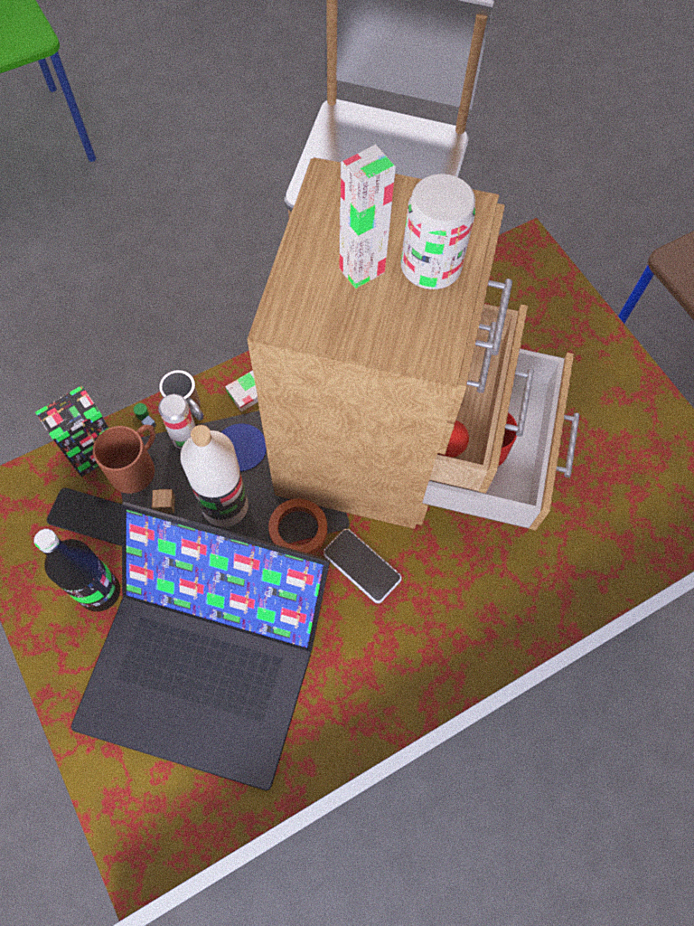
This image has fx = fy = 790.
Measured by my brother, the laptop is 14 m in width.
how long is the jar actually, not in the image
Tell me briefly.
That's around 5.6 inches.
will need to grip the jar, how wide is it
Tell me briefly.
Just about 3.1 inches.
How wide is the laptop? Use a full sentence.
Roughly 13.9 inches. The 14 m figure must have the wrong number or unit.
